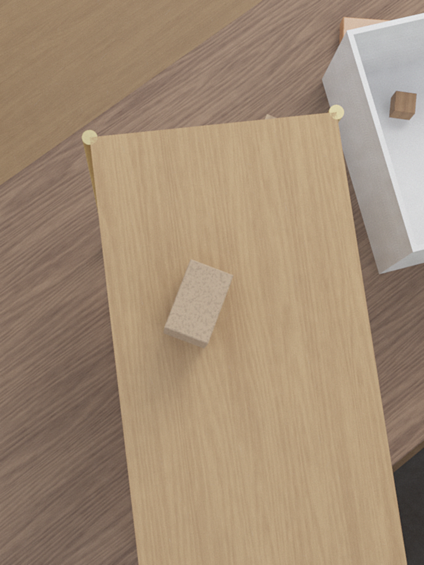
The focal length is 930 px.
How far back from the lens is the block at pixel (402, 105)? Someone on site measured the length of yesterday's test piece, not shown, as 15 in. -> The scene depth at the block at pixel (402, 105) is 52.5 in.
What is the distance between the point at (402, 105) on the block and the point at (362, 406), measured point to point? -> Straight-line distance, the point at (402, 105) on the block to the point at (362, 406): 25.4 in.
